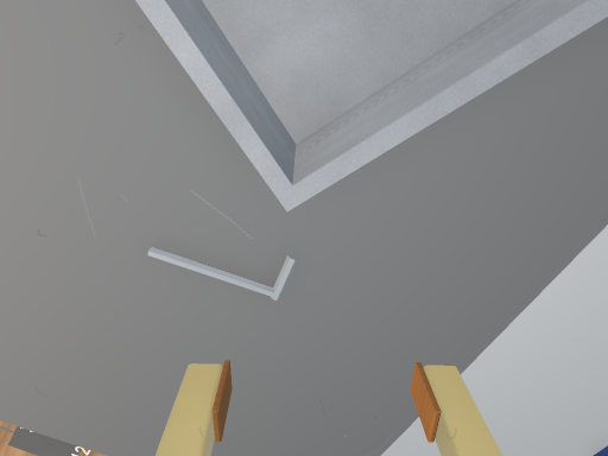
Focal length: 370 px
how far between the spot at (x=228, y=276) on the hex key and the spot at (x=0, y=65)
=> 15 centimetres
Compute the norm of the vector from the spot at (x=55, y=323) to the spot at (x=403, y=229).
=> 22 centimetres
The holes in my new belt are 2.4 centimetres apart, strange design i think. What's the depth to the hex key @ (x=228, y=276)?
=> 21 centimetres
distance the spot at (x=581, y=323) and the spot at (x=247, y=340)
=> 133 centimetres
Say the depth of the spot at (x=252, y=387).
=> 26 centimetres
